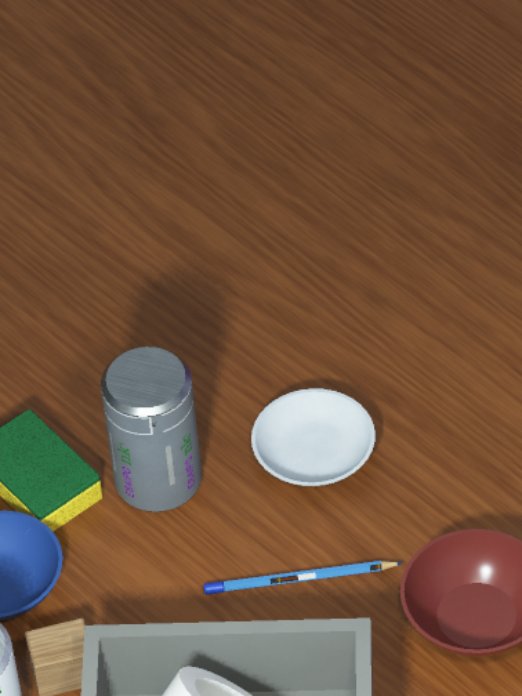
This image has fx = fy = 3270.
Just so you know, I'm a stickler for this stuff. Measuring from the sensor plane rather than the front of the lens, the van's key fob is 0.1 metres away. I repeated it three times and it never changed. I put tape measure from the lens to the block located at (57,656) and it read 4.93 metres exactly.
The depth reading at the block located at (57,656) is 4.93 metres.
